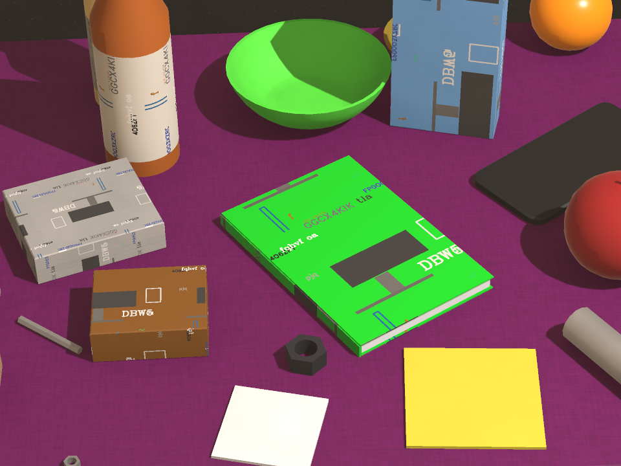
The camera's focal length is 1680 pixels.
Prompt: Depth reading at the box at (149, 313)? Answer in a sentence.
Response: Along the camera's viewing axis, the box at (149, 313) is 117.8 centimetres out.

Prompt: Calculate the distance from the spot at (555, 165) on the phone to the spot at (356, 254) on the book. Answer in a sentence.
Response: In the real scene, the spot at (555, 165) on the phone and the spot at (356, 254) on the book are separated by 19.3 centimetres, point to point.

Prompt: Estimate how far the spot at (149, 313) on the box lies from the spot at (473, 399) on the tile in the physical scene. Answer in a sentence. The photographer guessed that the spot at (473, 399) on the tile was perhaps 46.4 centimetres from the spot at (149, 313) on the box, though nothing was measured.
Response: The Euclidean distance from the spot at (473, 399) on the tile to the spot at (149, 313) on the box measures 23.3 centimetres.

